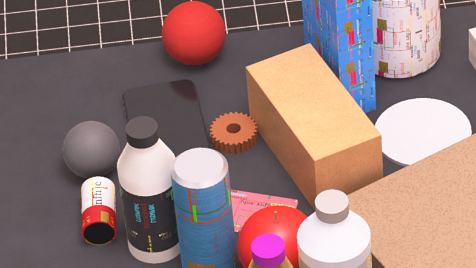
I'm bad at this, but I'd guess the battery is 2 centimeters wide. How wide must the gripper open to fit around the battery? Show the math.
Distance: about 218.2 cm
Edge pixels: (82, 211), (115, 210)
Size in the image = sqrt((115 - 82)^2 + (211 - 210)^2) = 33 px
Focal length: about 2270 px
True size = distance * size in the image / focal length = 218.2 * 33 / 2270 = 3.2 cm
